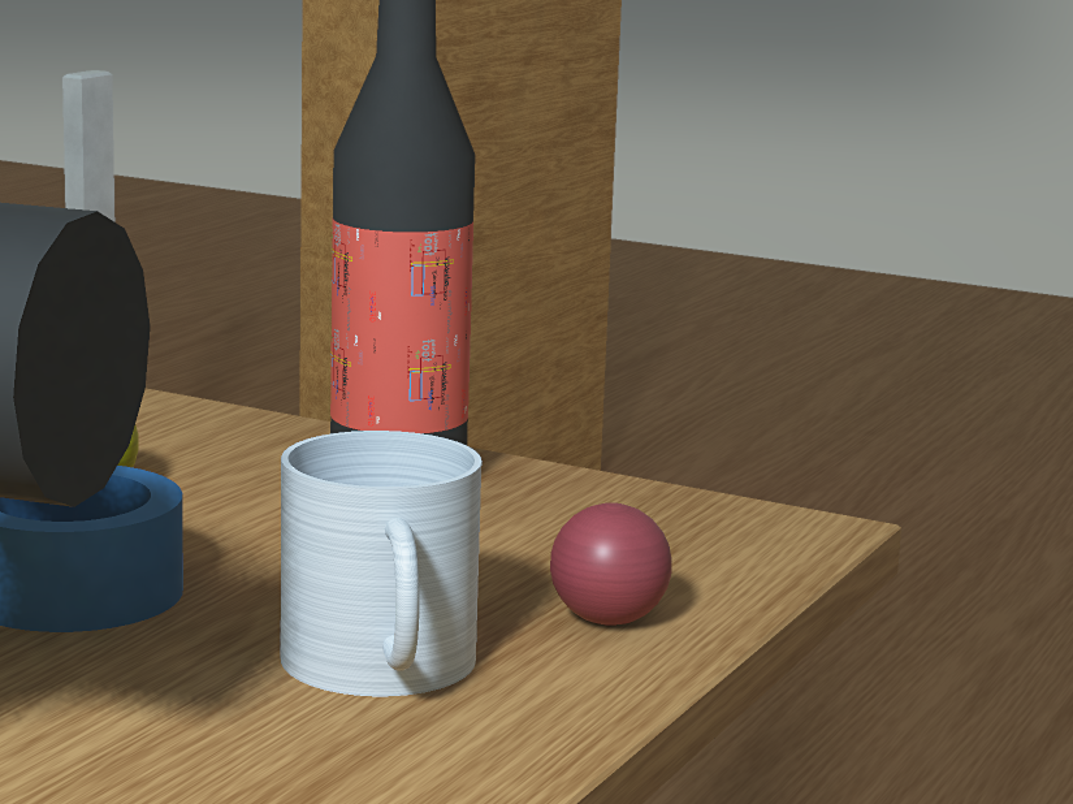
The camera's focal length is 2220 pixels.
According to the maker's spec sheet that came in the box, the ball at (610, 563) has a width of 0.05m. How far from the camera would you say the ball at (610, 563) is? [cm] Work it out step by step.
True size ≈ 5.0 cm (your figure)
Endpoints: (568, 521), (653, 607)
Size in pixels = √((653 - 568)² + (607 - 521)²) = 121 px
Depth = focal length × true size / size in pixels = 2220 × 5.0 / 121 = 91.7 cm
